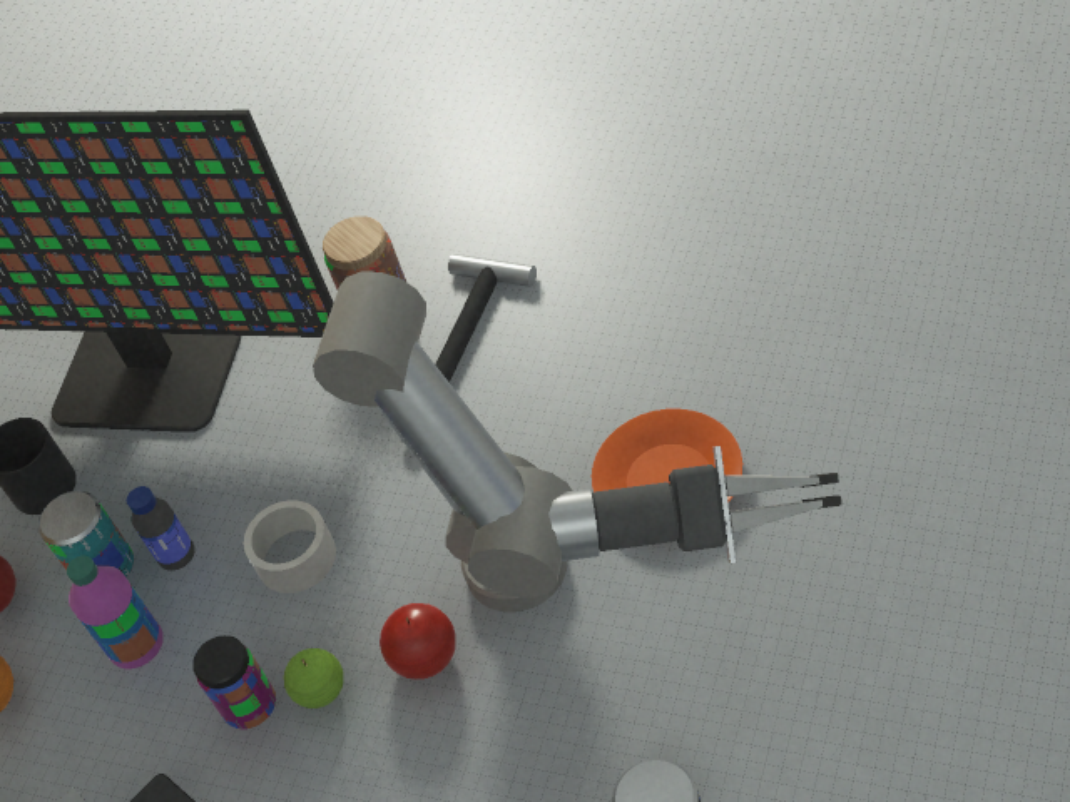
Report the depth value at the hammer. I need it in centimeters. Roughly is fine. Estimated at 224 cm.
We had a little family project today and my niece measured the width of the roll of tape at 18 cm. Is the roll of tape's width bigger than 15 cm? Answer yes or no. Yes
